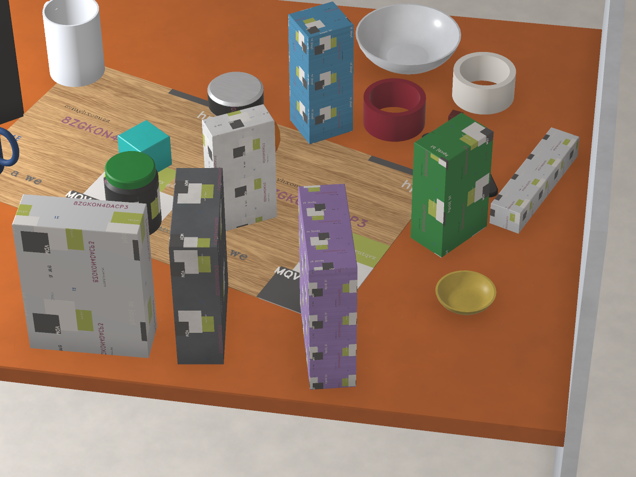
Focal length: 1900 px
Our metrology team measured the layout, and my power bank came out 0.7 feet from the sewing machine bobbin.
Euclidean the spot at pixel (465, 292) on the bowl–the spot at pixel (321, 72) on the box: 1.3 feet
